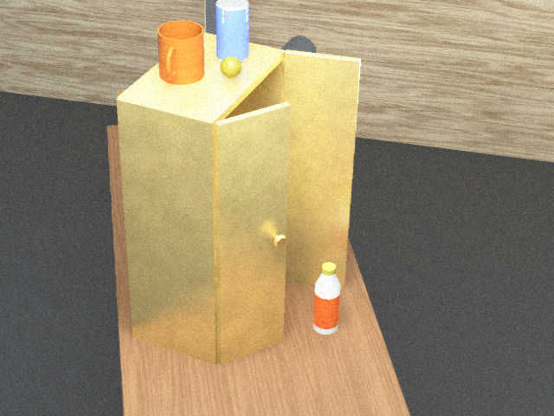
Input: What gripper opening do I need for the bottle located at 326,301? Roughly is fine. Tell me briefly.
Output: I'd estimate 6 cm.
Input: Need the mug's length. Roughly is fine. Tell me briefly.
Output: Roughly 13 cm at its longest.
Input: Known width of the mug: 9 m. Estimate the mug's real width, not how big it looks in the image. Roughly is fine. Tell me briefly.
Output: About 9 cm, going by the photo. Is 9 m a typo?
